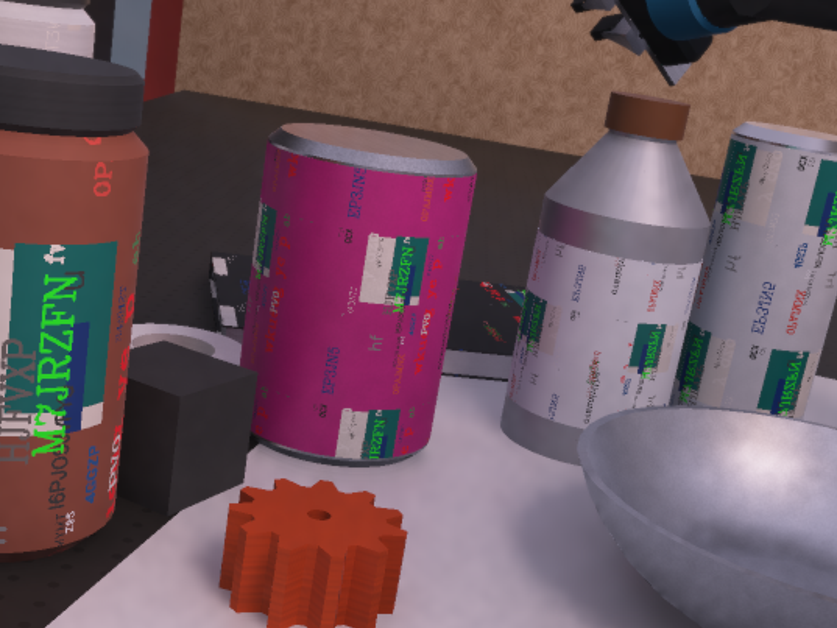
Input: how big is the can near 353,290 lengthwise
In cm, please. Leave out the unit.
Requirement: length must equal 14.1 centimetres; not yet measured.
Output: 11.9
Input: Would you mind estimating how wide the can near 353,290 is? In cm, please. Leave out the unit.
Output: 7.1
